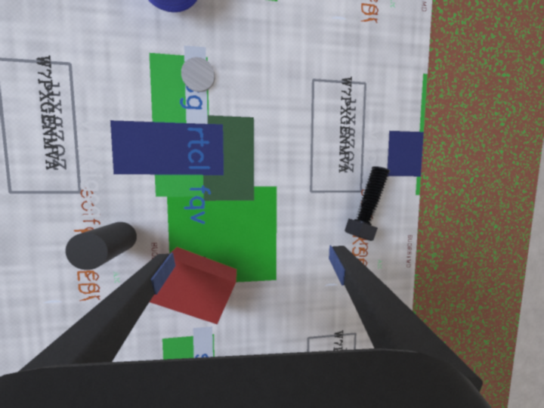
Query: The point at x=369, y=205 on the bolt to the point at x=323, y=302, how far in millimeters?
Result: 77
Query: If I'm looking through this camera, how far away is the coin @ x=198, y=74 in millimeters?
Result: 136
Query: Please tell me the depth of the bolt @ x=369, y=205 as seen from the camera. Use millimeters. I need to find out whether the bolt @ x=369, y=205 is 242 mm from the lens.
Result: 148
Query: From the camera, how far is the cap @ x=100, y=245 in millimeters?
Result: 110
